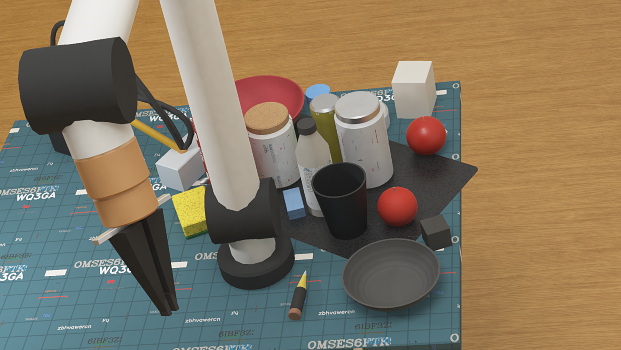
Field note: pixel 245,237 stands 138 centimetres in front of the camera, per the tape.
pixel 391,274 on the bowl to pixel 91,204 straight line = 44 centimetres
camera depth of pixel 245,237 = 138 centimetres
